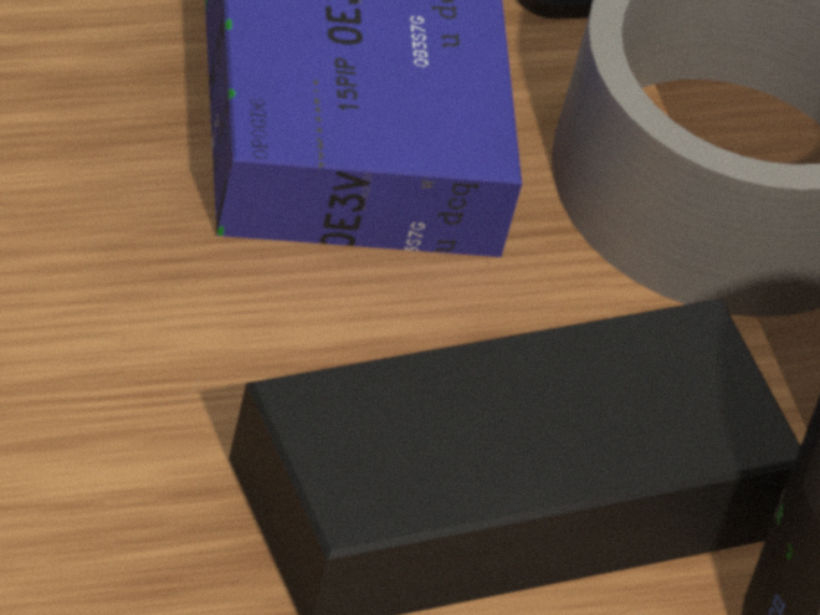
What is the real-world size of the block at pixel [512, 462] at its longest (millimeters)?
130 mm

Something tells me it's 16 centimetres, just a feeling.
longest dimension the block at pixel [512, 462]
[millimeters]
130 mm

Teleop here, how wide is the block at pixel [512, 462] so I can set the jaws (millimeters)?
61 mm

